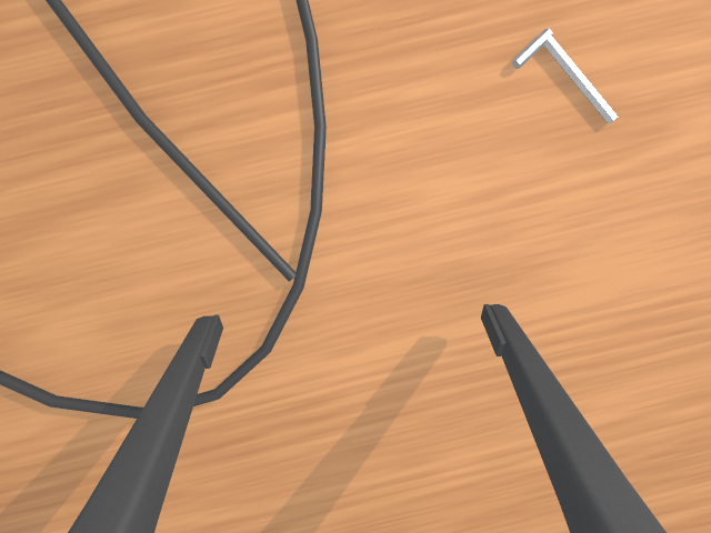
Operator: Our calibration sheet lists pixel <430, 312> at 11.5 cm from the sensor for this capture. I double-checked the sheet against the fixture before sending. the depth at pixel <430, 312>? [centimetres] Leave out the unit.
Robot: 11.5
